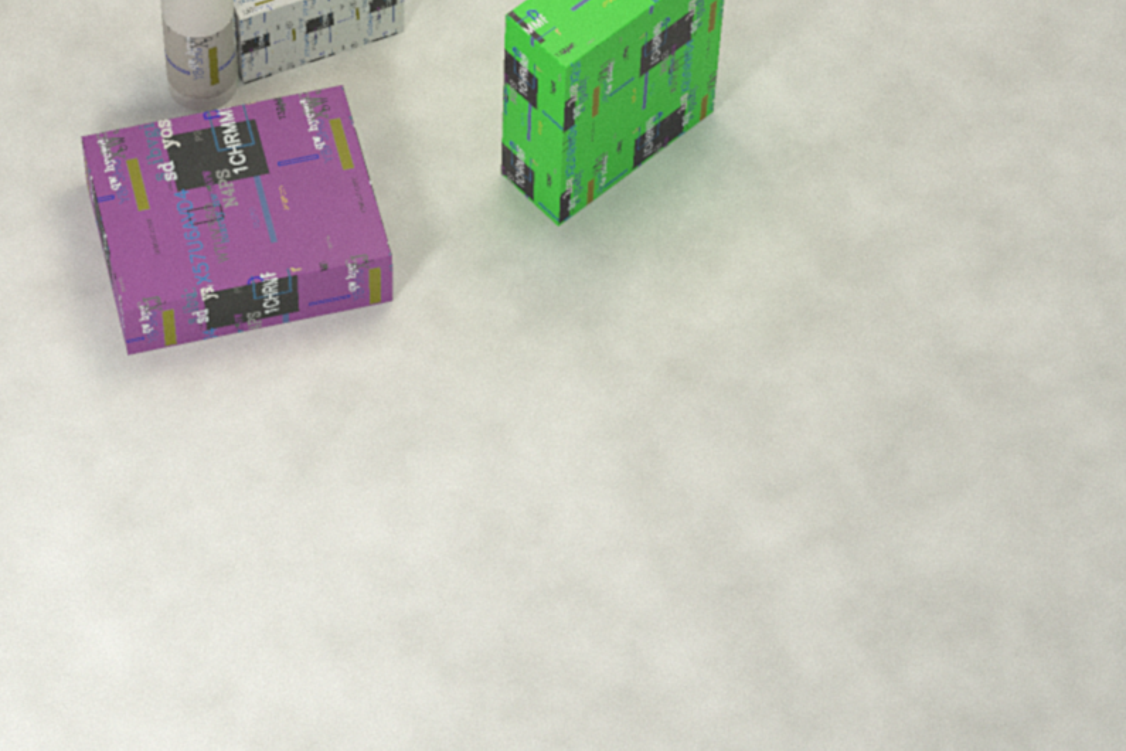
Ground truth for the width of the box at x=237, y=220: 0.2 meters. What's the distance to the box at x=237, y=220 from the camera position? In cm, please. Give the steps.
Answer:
Actual size = 20.0 cm (your figure)
Opposite edges: (102, 246), (373, 191)
Apparent size = √((373 − 102)² + (246 − 191)²) = 277 px
Focal length ≈ 4120 px
Depth = focal length × actual size ÷ apparent size = 4120 × 20.0 ÷ 277 = 297.5 cm
